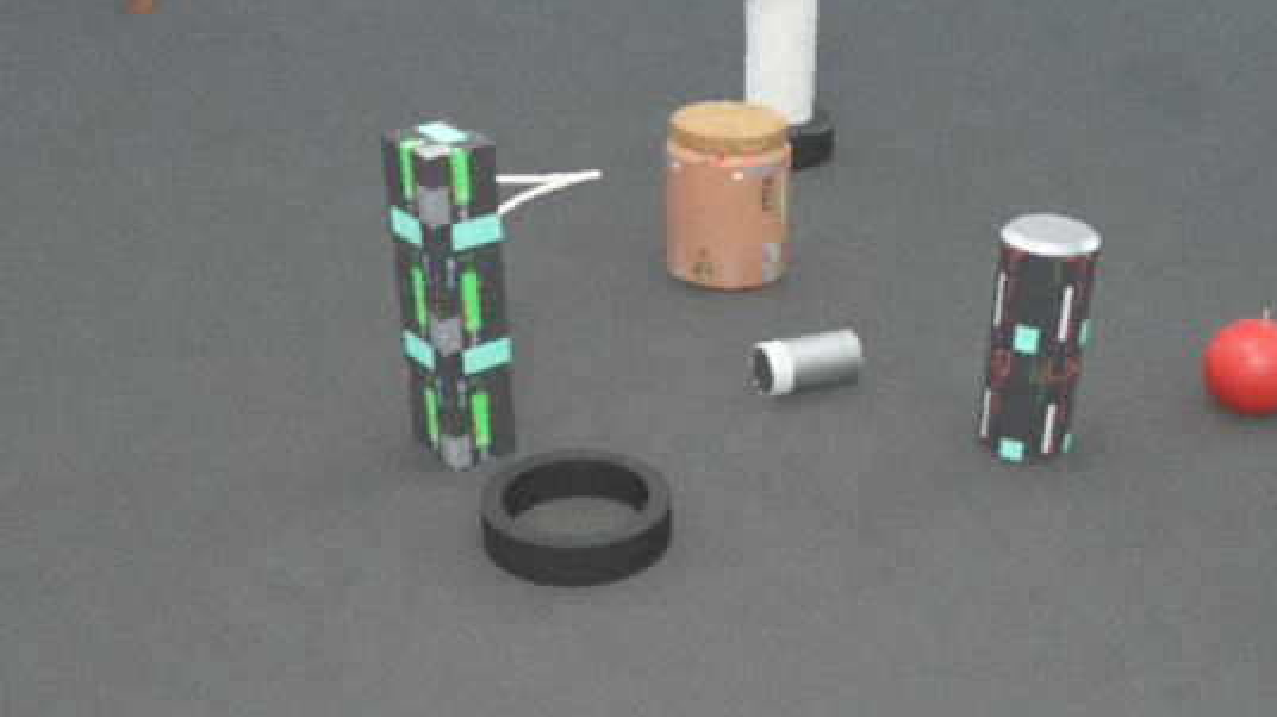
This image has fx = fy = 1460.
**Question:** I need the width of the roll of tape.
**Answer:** About 0.094 meters.

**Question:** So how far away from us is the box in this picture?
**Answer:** Roughly 0.761 meters.

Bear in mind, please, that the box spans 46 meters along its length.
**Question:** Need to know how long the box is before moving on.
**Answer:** That 46 meters doesn't fit this picture. I'd estimate 0.186 meters.

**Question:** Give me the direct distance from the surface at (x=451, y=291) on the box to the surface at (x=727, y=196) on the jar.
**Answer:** approx 0.291 meters

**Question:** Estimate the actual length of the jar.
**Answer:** 0.131 meters or so.

